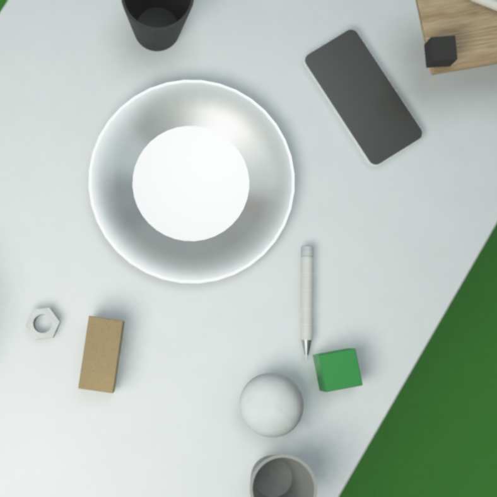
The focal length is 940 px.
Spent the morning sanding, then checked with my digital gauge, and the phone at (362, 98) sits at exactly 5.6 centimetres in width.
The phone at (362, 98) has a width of 5.6 centimetres.
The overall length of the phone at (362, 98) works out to 11.5 centimetres.
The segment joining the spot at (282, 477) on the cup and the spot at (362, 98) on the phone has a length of 32.8 centimetres.
